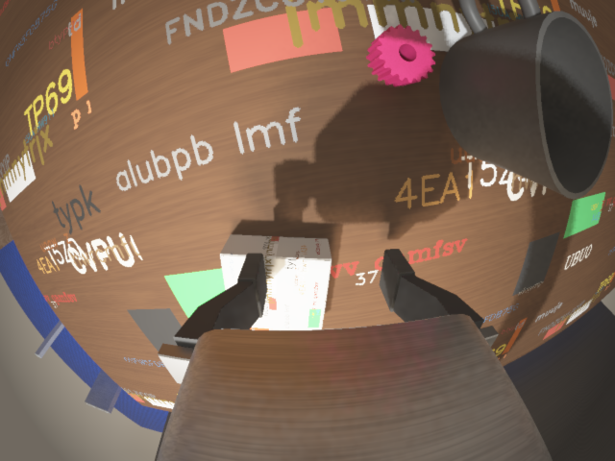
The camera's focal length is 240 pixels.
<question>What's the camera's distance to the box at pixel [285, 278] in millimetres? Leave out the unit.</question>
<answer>139</answer>
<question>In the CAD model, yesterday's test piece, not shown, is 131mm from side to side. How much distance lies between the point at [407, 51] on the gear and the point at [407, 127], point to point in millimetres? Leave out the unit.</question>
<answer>45</answer>
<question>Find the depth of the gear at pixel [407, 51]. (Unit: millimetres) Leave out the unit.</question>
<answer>95</answer>
